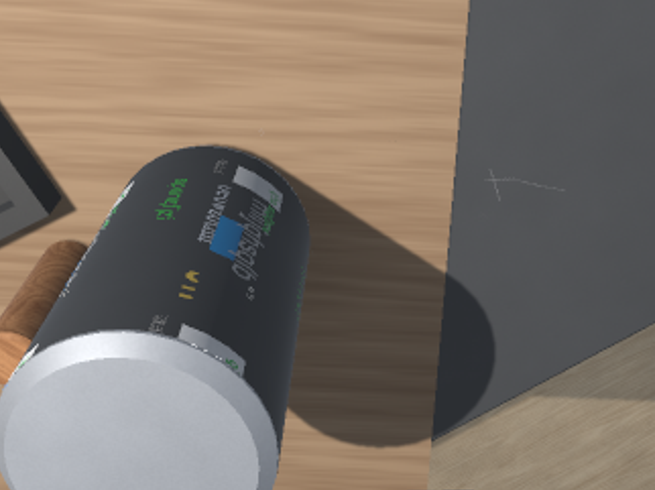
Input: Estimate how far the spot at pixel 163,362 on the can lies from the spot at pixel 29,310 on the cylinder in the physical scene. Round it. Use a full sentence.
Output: The segment joining the spot at pixel 29,310 on the cylinder and the spot at pixel 163,362 on the can has a length of 10 cm.
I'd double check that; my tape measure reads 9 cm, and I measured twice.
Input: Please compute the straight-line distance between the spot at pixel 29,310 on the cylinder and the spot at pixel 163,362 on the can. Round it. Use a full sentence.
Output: The distance from the spot at pixel 29,310 on the cylinder to the spot at pixel 163,362 on the can is 9 cm.
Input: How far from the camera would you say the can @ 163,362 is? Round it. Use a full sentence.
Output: The range from the camera to the can @ 163,362 is 19 cm.
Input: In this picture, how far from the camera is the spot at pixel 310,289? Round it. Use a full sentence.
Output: The camera sees the spot at pixel 310,289 at a depth of 31 cm.
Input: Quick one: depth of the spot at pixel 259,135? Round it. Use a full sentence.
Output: The camera is separated from the spot at pixel 259,135 by 29 cm.
